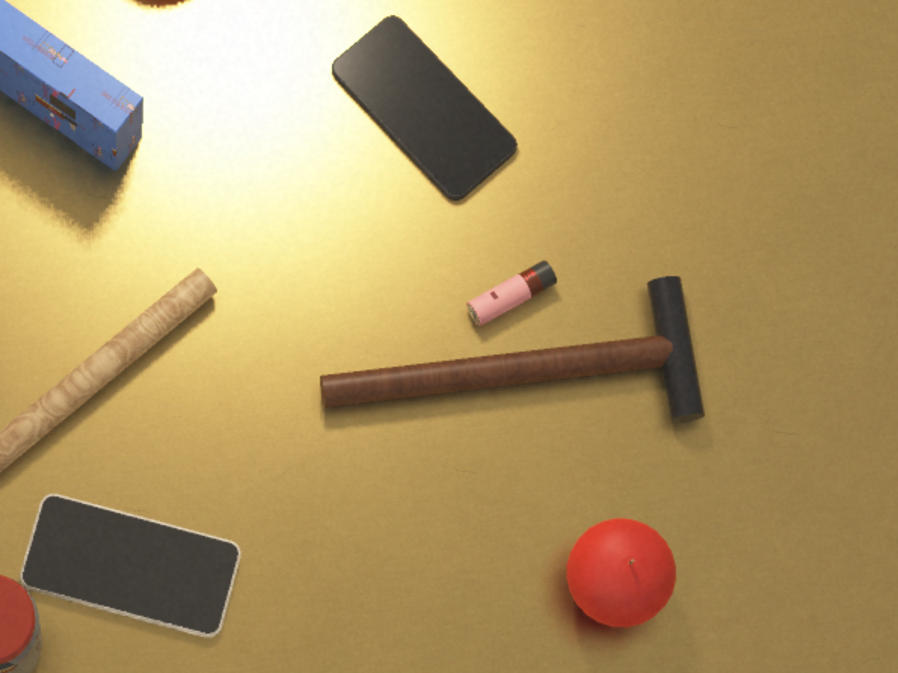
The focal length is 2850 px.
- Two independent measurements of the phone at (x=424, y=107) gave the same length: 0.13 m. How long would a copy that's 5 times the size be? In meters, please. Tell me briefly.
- That would be 0.65 m.
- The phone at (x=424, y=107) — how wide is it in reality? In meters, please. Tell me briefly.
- In reality, the phone at (x=424, y=107) is 0.06 m wide.
